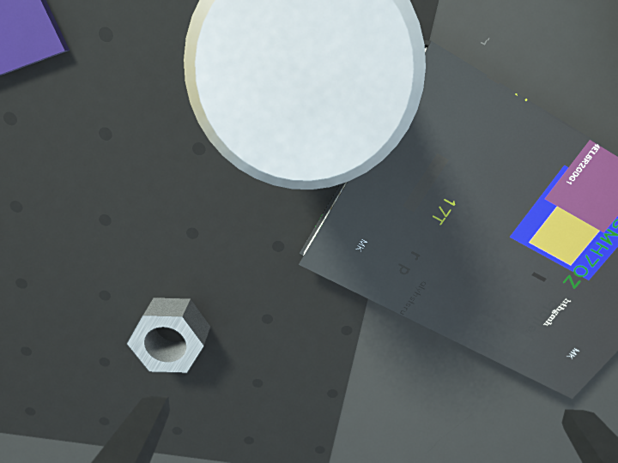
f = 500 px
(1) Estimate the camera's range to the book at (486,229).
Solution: around 26.2cm
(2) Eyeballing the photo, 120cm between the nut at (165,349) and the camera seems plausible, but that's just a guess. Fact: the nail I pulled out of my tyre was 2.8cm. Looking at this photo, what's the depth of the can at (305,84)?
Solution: around 13.3cm
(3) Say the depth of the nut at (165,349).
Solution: around 30.2cm
